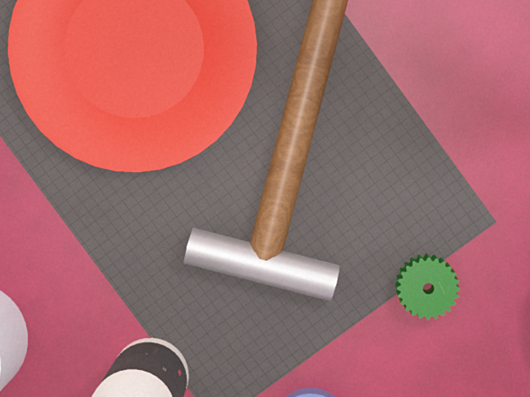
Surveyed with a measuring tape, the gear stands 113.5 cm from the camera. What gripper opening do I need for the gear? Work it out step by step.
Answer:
Depth ≈ 113.5 cm (as stated)
Endpoints: (402, 304), (451, 268)
Size in the image = √((451 - 402)² + (304 - 268)²) = 61 px
Focal length ≈ 1360 px
True size = depth · size in the image / focal length = 113.5 · 61 / 1360 = 5.1 cm
